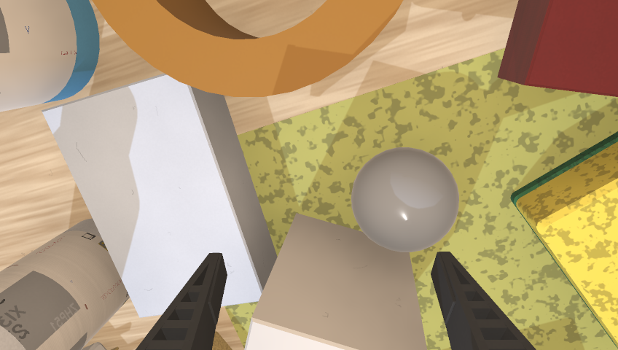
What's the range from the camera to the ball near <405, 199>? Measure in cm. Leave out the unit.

13.6

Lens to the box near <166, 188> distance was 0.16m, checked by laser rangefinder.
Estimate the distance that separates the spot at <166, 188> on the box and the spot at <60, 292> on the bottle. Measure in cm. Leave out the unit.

6.2

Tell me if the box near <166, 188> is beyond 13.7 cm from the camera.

yes

